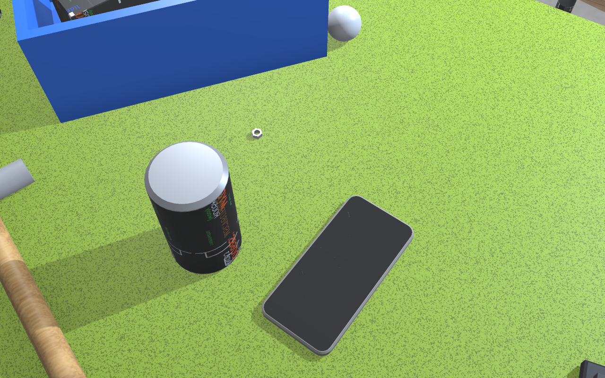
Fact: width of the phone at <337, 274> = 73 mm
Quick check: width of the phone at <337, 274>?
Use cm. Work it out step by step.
Actual span = 7.3 cm, as given
No estimate is needed, so the answer is 7.3 cm.
